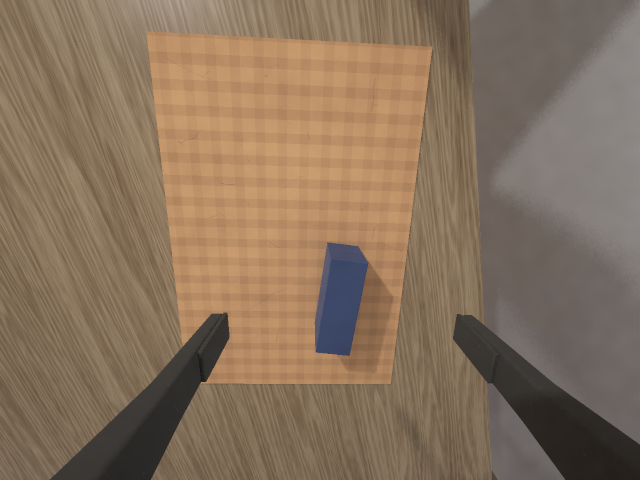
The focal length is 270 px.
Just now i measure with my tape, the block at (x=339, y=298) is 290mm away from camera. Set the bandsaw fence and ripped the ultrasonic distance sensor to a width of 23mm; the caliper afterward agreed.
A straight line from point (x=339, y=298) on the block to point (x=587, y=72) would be 750mm long.
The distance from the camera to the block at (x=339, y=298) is 290mm.
